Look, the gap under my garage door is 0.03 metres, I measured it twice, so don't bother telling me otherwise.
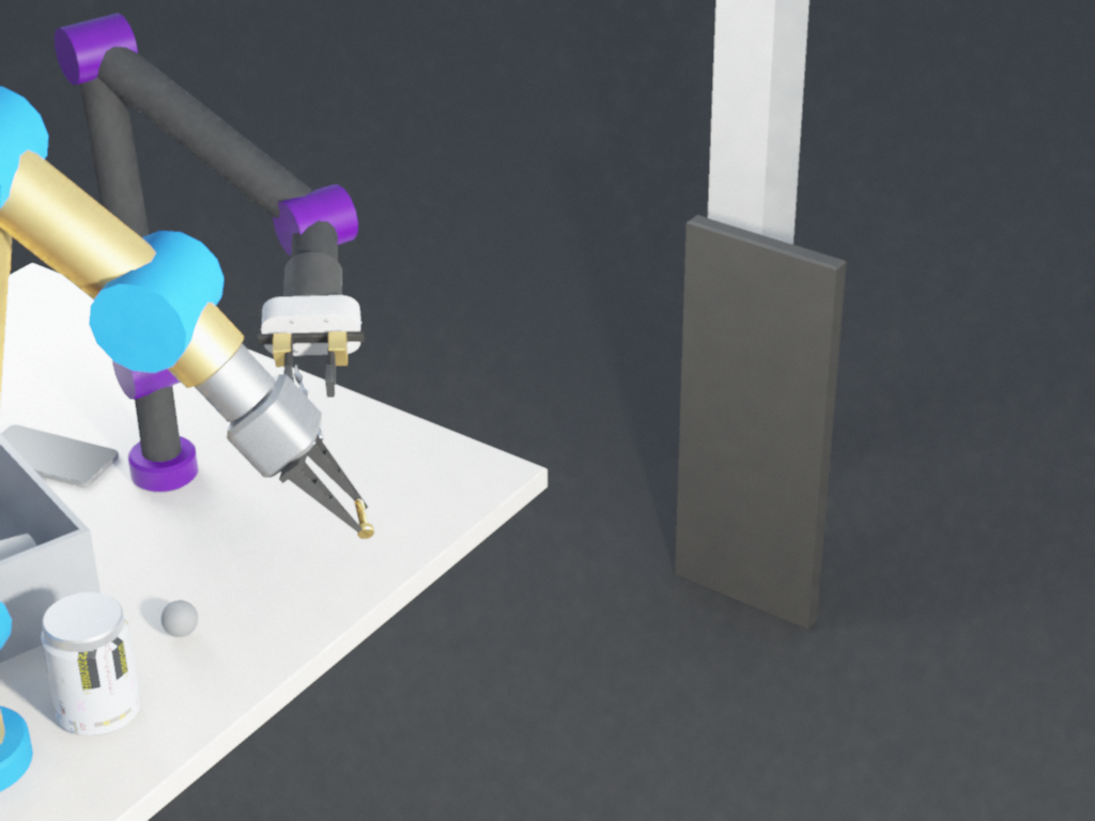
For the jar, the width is 0.08 metres.
